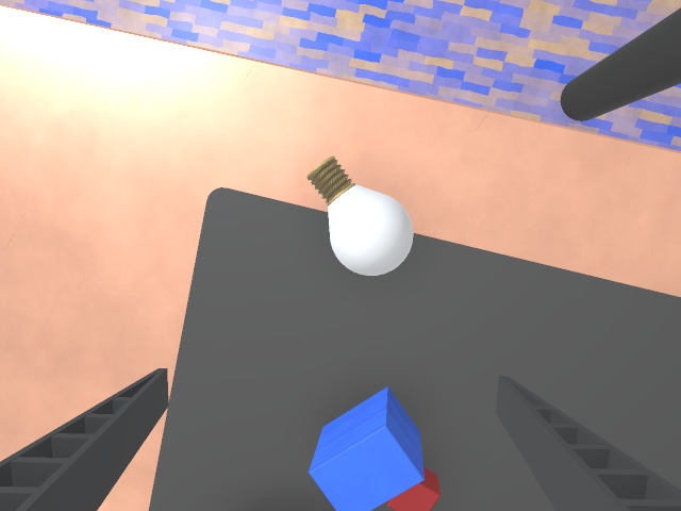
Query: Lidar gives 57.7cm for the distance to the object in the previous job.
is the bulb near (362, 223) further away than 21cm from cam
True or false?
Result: true
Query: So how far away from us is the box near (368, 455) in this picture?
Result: 31.6cm
